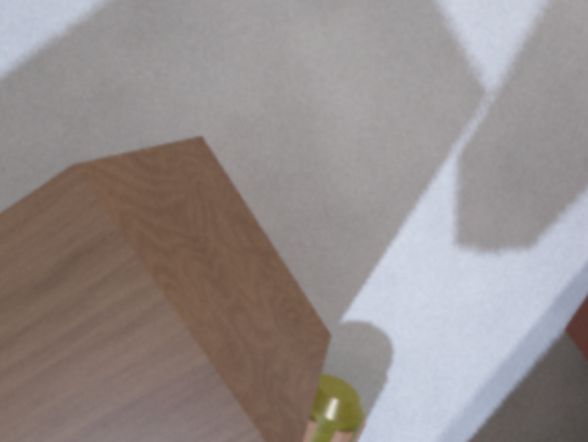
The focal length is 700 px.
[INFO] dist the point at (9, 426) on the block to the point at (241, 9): 9 centimeters
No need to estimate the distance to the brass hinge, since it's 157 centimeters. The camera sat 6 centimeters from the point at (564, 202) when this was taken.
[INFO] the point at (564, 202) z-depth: 6 centimeters
